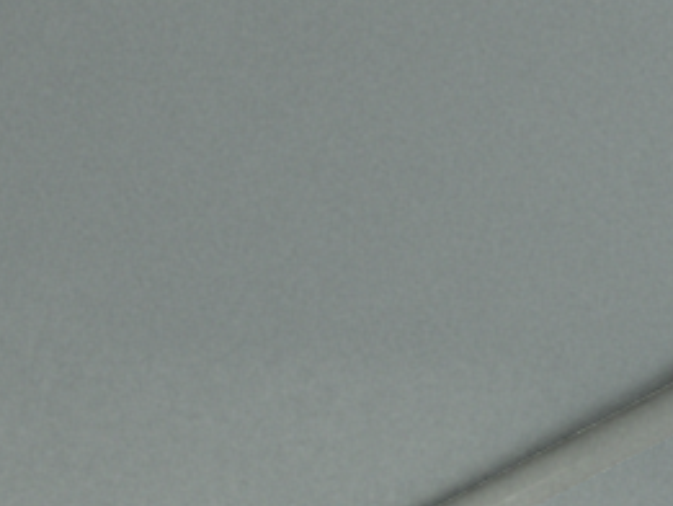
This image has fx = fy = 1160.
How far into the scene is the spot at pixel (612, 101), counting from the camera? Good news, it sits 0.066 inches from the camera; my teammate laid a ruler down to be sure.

About 4.9 inches, going by the photo. Is 0.066 inches a typo?

